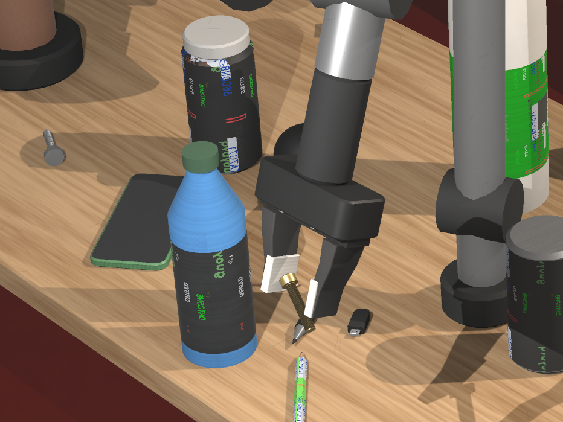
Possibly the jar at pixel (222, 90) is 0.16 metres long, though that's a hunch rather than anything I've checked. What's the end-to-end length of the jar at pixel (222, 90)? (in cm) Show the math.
Distance from the camera ~ 247.1 cm
Edges: (214, 15), (228, 173)
Apparent span = sqrt((228 - 214)**2 + (173 - 15)**2) = 159 px
Focal length ~ 2620 px
Actual span = distance from the camera * apparent span / focal length = 247.1 * 159 / 2620 = 15.0 cm
